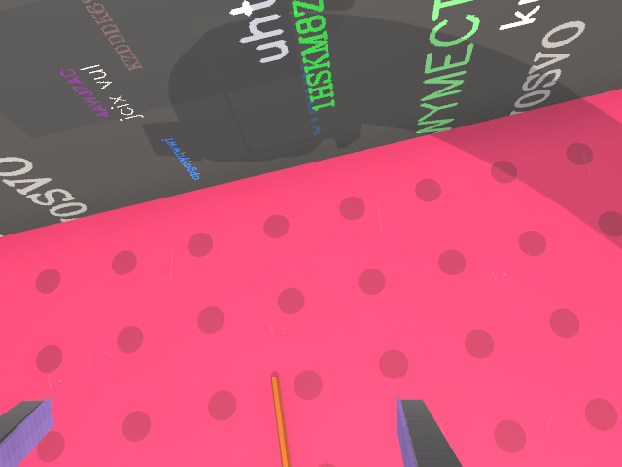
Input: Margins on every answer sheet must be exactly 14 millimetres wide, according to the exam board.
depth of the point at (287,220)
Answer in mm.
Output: About 364 millimetres
